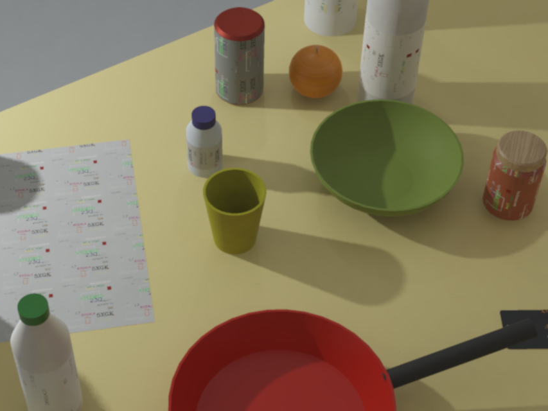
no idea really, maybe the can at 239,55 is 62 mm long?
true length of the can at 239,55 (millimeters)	132
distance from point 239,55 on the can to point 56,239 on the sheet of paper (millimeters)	335
